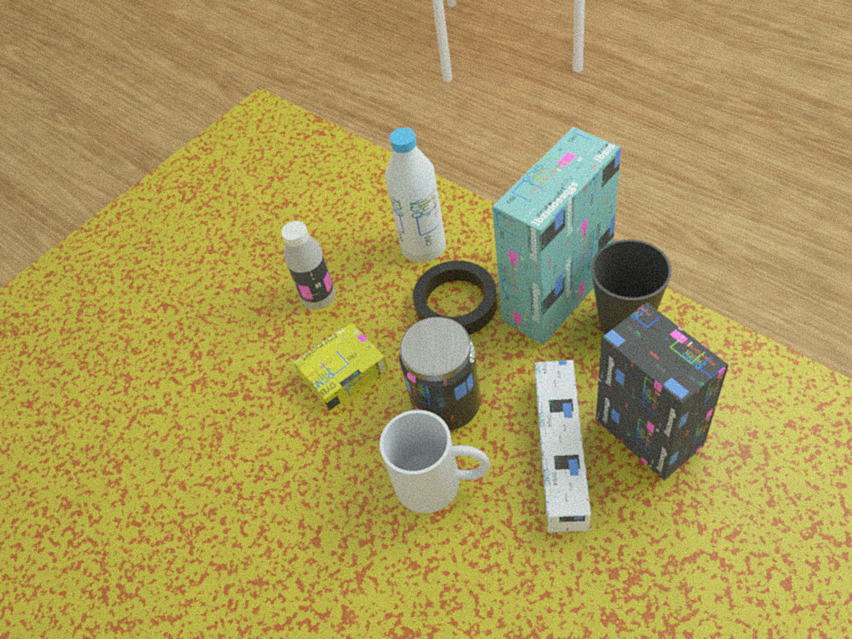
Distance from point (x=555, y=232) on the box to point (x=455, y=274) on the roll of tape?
That's roughly 8.9 in.
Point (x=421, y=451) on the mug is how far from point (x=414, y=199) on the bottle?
Just about 12.1 in.
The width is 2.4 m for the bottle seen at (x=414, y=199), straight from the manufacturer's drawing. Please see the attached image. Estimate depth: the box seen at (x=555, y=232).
The camera is 34.2 in from the box seen at (x=555, y=232).
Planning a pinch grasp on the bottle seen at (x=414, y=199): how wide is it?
It looks closer to 2.4 in, so I'd double-check that 2.4 m.
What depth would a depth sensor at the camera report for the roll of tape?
It's about 42.1 in away.
